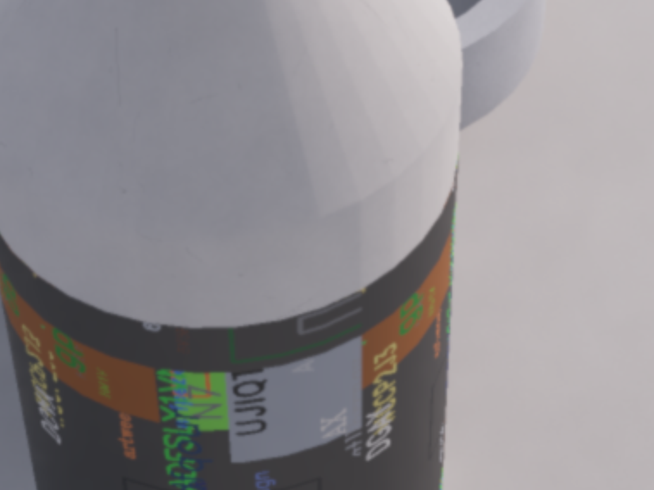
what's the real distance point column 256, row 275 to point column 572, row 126 ~0.192 m
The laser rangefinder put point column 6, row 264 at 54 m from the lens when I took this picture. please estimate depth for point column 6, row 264 About 0.301 m, going by the photo. Is 54 m a typo?
